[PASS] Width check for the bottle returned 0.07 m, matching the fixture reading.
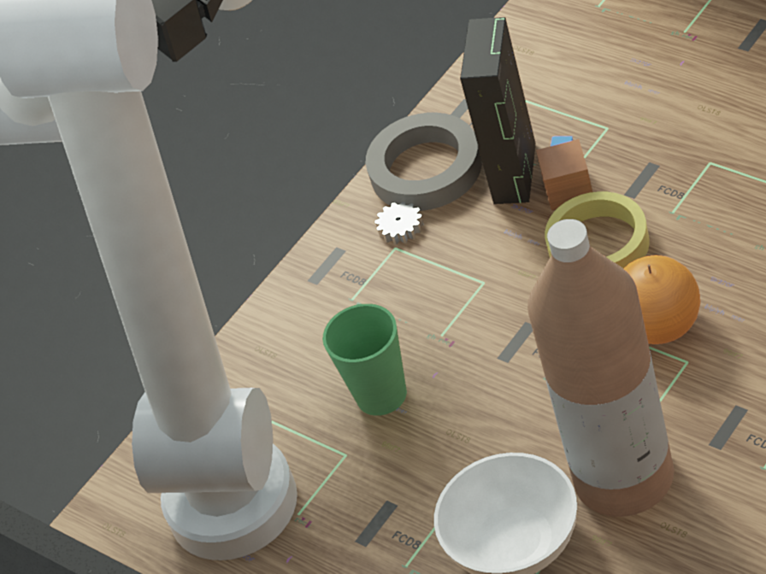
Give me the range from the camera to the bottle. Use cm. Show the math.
True size = 7.0 cm (from the question)
Opposite edges: (545, 378), (651, 356)
Size in pixels = √((651 - 545)² + (378 - 356)²) = 108 px
Focal length ≈ 2190 px
Distance = focal length · true size / size in pixels = 2190 · 7.0 / 108 = 141.9 cm
